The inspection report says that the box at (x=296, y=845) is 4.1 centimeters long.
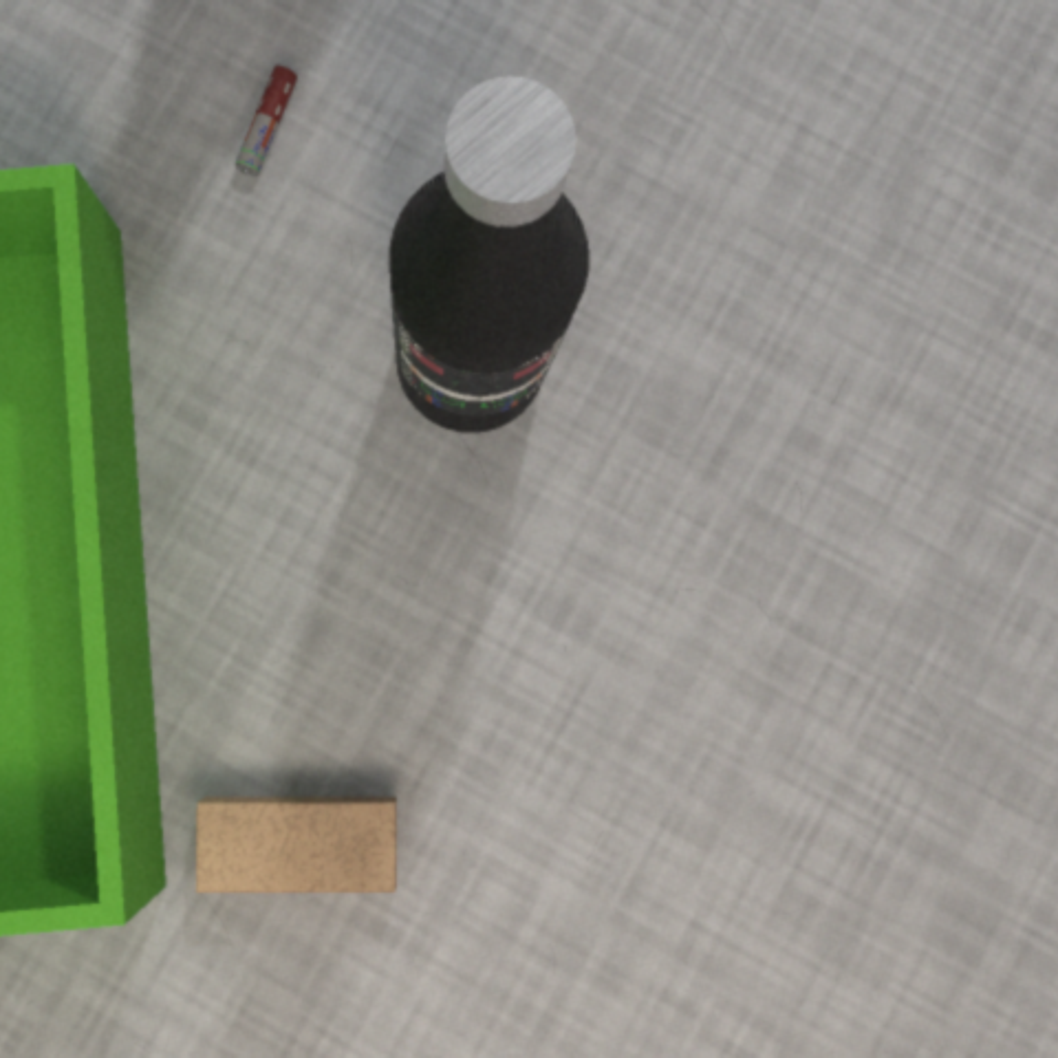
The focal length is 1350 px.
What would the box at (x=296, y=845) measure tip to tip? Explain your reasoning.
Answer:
Real size = 4.1 cm (from the question)
No estimate is needed, so the answer is 4.1 cm.
